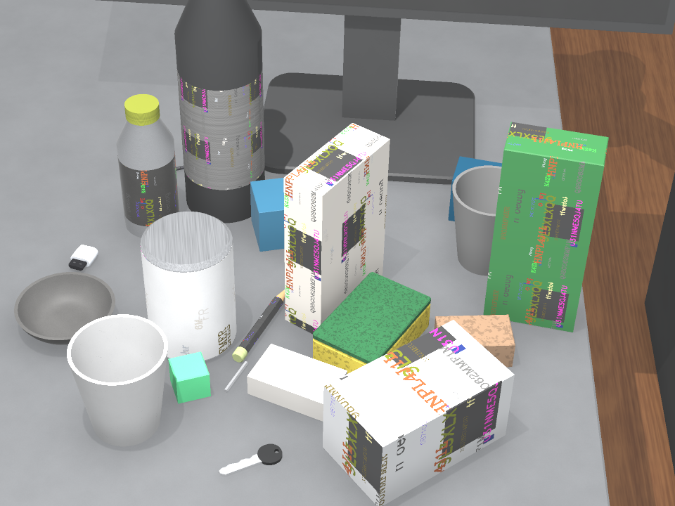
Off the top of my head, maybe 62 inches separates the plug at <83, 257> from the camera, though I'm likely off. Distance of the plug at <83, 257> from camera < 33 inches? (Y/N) N.
